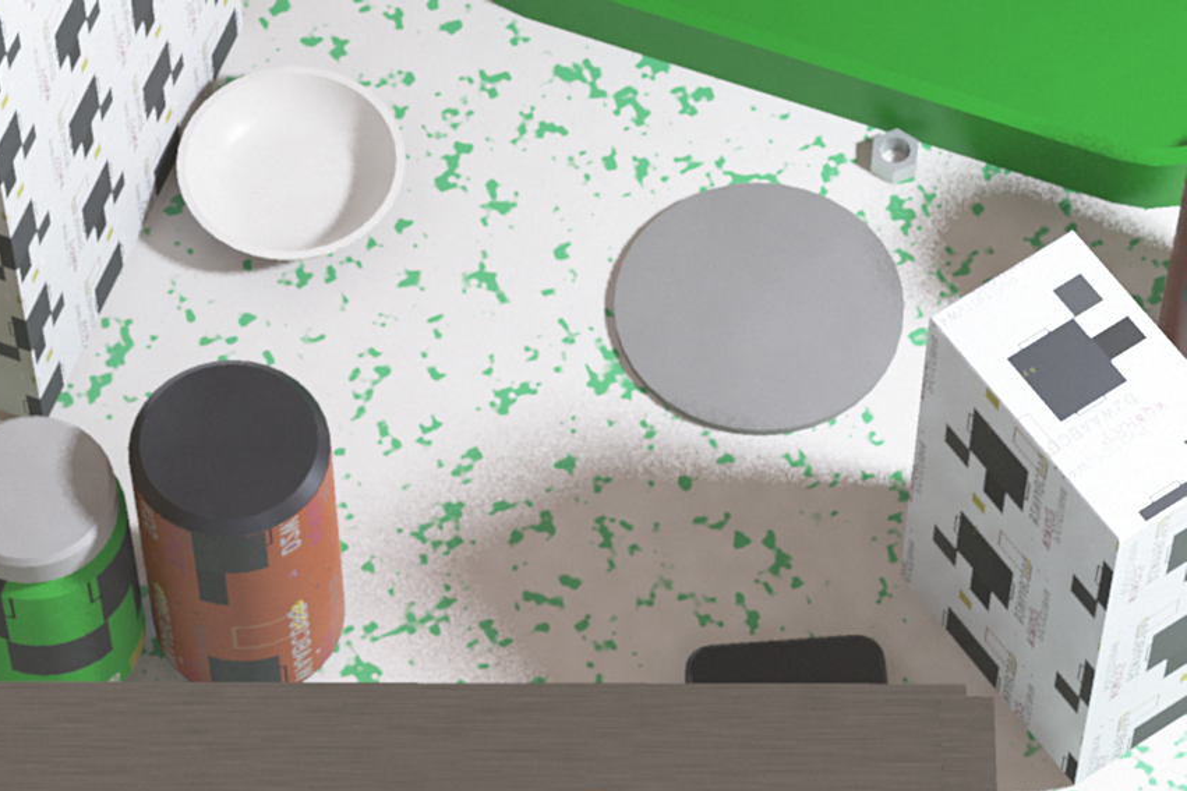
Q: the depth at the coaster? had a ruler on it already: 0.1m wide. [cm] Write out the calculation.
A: True size = 10.0 cm (your figure)
Edges: (614, 309), (903, 309)
Size in pixels = 903 - 614 = 289 px
Focal length ≈ 5280 px
Depth = focal length · true size / size in pixels = 5280 · 10.0 / 289 = 182.7 cm
